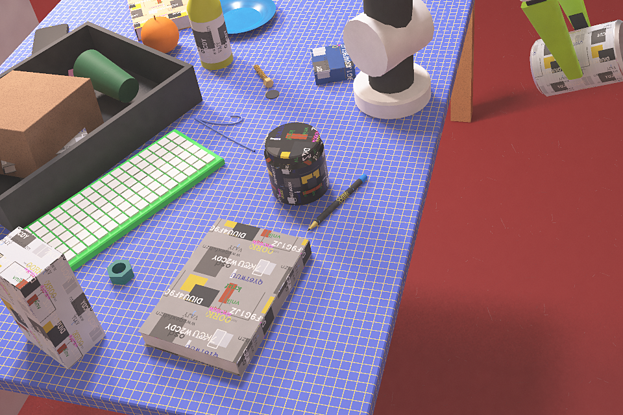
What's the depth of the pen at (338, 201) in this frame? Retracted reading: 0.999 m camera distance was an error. 1.142 m
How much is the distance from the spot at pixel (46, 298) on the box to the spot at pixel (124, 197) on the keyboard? 0.304 m
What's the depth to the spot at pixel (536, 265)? 2.204 m
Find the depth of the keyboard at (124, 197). 1.198 m
